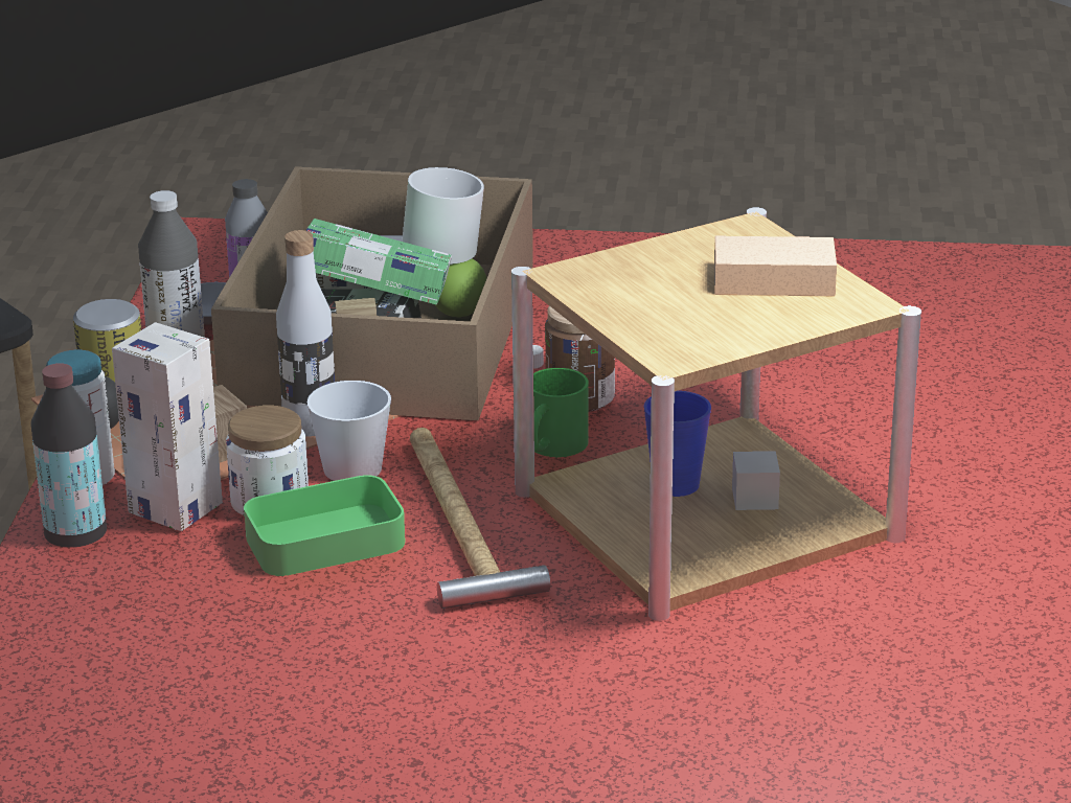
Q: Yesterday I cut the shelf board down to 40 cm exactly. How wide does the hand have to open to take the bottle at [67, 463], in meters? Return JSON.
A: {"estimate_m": 0.06}
